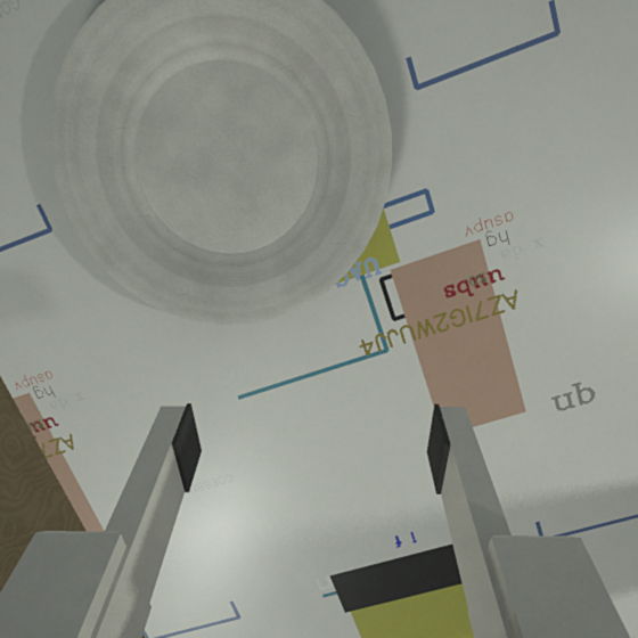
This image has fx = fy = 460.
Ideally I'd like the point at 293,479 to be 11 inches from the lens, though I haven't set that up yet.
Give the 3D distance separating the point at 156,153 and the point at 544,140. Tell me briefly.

~8.1 inches

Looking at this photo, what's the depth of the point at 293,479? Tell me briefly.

Its depth is about 11.7 inches.

